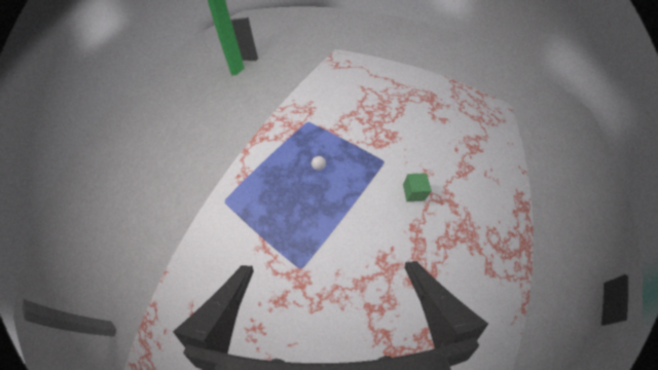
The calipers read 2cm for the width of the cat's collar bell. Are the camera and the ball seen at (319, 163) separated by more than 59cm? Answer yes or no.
No.
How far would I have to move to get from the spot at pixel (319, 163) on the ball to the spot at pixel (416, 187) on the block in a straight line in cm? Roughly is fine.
18
